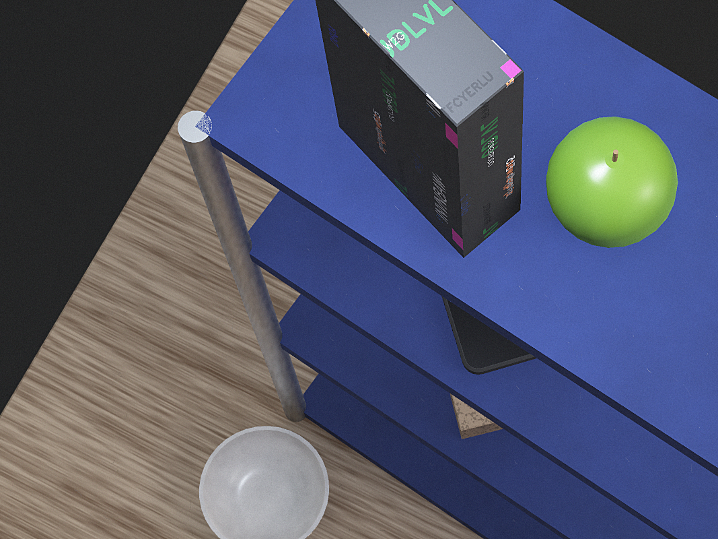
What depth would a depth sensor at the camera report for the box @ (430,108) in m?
0.914 meters
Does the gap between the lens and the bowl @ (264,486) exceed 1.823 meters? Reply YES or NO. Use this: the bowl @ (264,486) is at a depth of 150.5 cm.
NO
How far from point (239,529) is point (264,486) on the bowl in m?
0.037 meters
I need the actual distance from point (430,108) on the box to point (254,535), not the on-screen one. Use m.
0.696 meters
